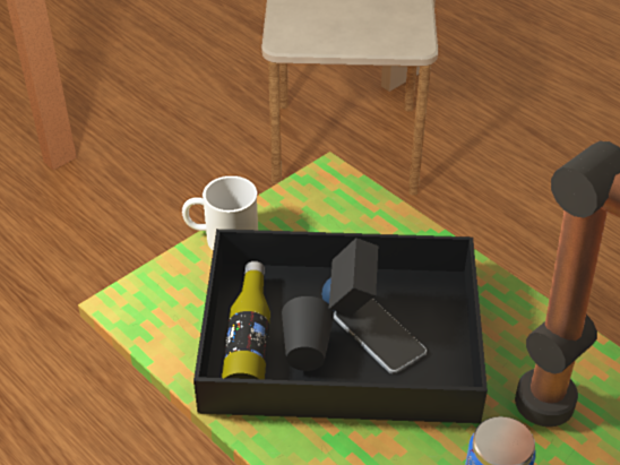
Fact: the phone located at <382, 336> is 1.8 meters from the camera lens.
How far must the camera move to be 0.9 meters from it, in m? It works out to 0.9 meters.
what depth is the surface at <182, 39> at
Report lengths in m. The z-distance from the camera to the surface at <182, 39> is 3.98 meters.
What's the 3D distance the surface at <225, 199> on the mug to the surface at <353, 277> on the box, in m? Taking depth into account, the surface at <225, 199> on the mug and the surface at <353, 277> on the box are 0.38 meters apart.
